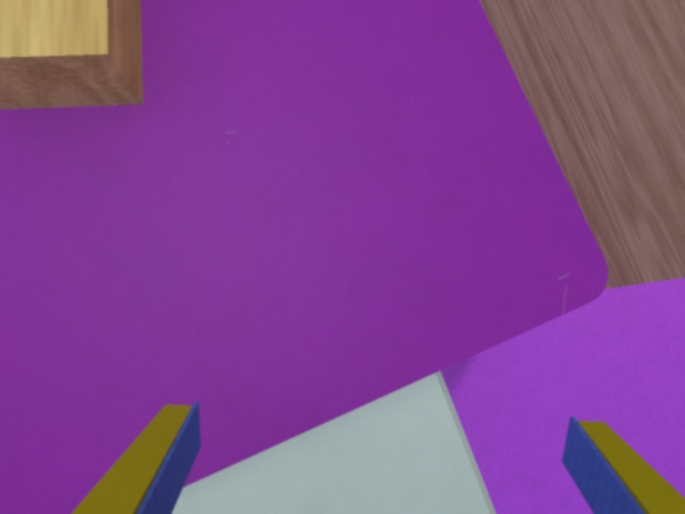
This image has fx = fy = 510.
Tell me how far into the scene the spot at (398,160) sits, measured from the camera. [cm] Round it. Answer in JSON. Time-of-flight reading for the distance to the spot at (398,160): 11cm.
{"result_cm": 11}

